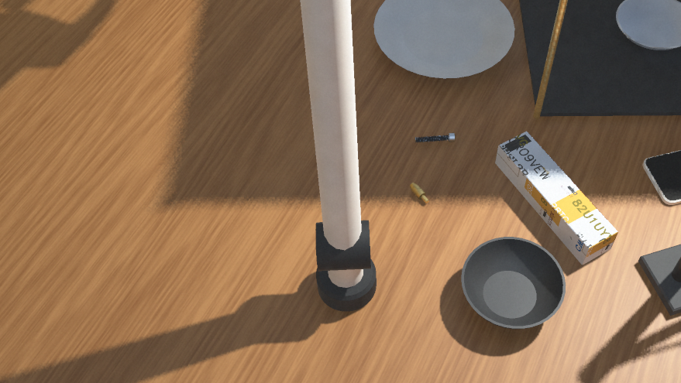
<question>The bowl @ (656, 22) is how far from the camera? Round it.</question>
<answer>46 in</answer>
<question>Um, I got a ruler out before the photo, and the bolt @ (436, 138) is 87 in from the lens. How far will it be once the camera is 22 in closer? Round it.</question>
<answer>65 in</answer>
